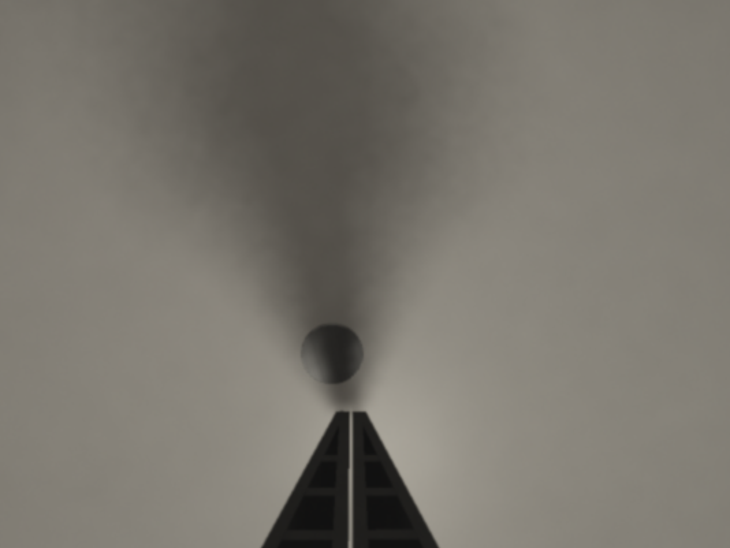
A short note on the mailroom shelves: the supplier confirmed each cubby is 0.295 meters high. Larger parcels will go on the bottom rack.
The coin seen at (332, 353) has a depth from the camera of 0.173 meters.
